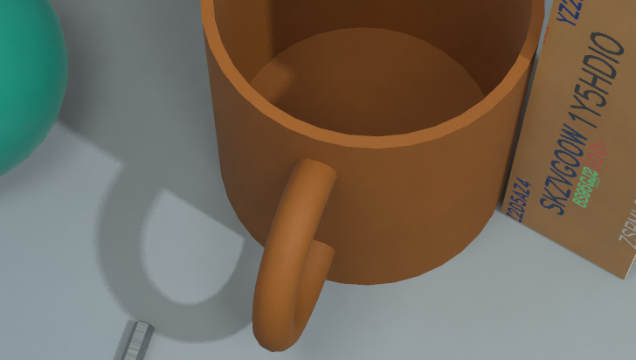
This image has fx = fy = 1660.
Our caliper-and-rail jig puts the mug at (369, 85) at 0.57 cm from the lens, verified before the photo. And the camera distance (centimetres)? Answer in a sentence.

I think there's been a mix-up: it looks like 47 cm, not 0.57 cm.

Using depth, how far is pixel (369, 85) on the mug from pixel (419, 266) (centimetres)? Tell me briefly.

Straight line: 6 cm.

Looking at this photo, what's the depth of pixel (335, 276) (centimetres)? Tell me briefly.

About 44 cm from the camera.

